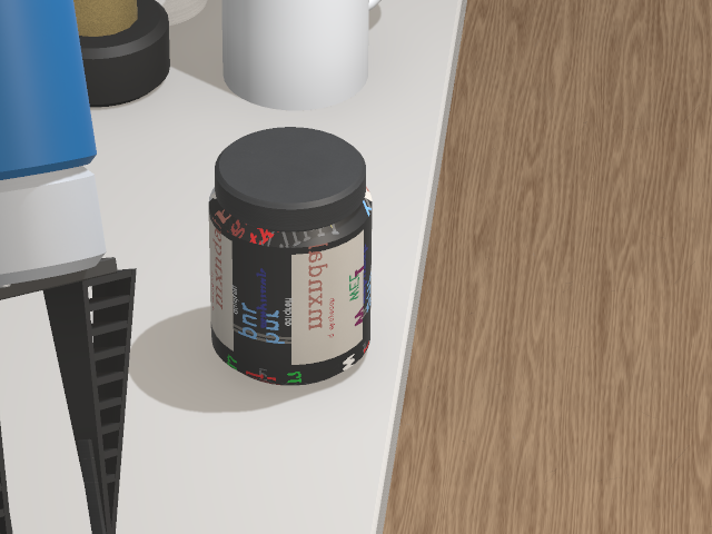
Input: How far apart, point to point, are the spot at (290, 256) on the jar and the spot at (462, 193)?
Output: 1.309 meters.
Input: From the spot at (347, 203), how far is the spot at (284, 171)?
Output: 0.033 meters.
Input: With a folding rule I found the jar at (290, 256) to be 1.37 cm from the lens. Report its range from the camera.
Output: Roughly 1.37 meters. The 1.37 cm figure must have the wrong number or unit.
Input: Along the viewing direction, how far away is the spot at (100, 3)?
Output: 1.595 meters.
